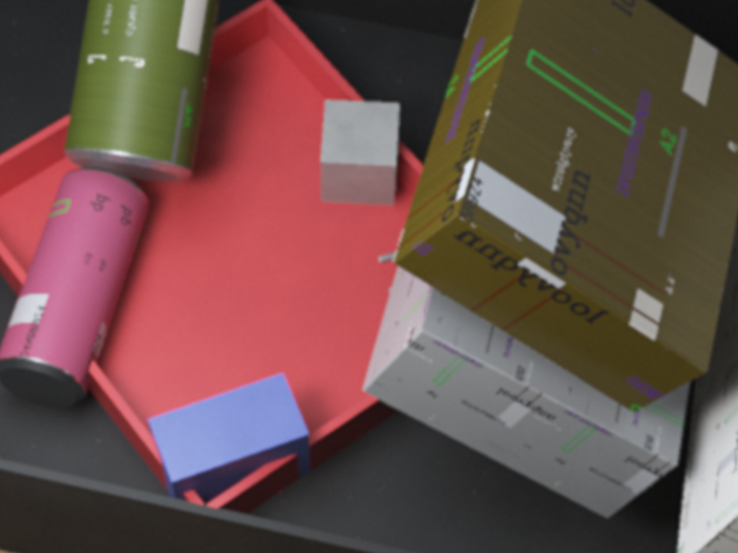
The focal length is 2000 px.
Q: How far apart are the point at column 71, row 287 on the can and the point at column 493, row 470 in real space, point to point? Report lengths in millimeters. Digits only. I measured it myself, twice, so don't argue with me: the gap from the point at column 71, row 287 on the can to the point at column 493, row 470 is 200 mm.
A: 200
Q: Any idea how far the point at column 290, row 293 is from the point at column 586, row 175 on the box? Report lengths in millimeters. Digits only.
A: 191
